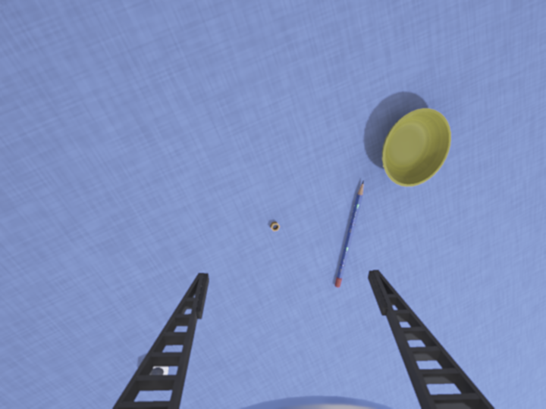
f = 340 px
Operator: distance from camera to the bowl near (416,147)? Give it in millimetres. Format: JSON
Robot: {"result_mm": 393}
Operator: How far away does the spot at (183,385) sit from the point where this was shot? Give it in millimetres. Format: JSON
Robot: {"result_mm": 112}
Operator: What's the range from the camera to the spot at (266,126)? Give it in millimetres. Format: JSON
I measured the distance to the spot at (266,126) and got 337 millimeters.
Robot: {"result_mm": 337}
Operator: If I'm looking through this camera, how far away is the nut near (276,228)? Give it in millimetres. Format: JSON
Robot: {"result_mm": 382}
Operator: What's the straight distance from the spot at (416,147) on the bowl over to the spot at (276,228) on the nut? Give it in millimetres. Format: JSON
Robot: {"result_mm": 189}
